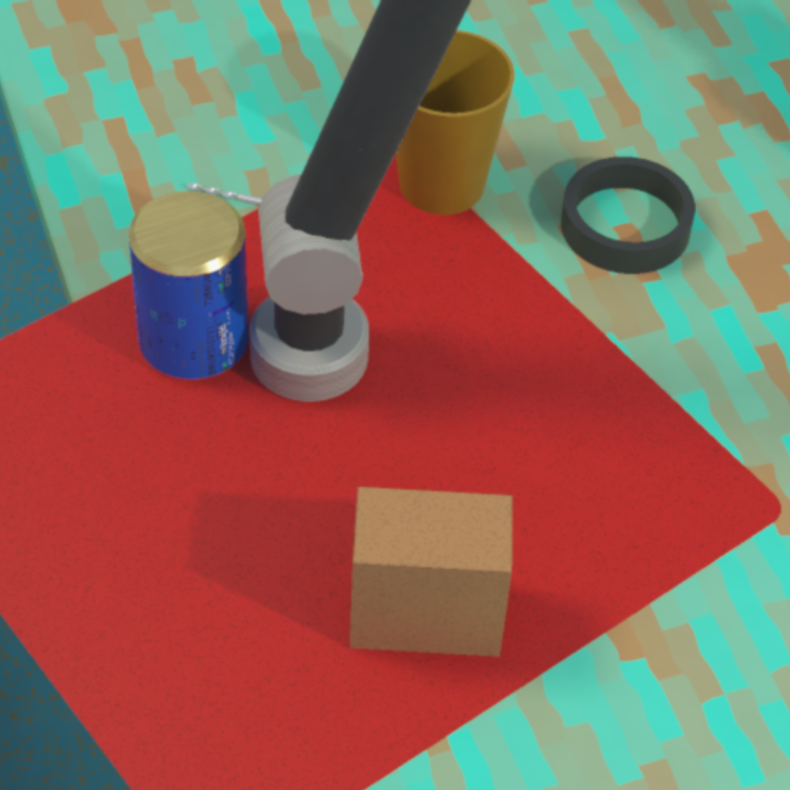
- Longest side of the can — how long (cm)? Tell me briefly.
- It's about 12.5 centimeters long.
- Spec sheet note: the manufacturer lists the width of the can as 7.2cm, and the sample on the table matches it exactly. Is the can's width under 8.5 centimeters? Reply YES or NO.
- YES.
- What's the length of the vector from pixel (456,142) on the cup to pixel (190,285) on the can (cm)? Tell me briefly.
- Straight line: 22.8 centimeters.
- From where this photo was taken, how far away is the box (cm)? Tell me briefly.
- The camera is 116.8 centimeters from the box.
